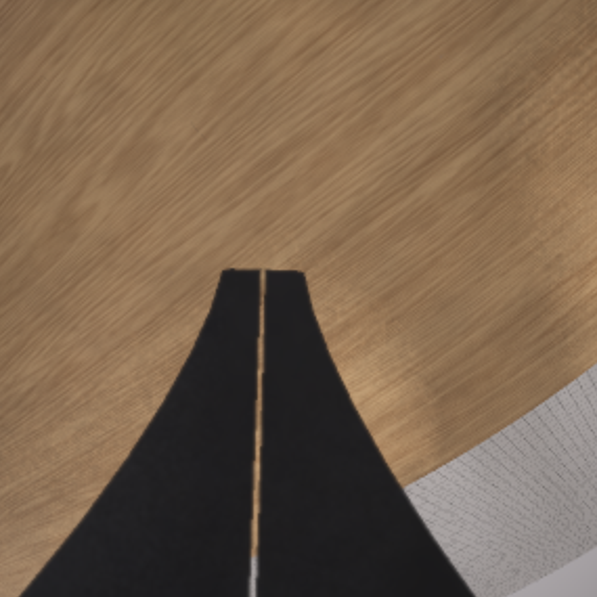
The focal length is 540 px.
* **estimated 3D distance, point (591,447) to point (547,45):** 231 cm
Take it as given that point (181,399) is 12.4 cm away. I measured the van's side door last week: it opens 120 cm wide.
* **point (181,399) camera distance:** 12.4 cm
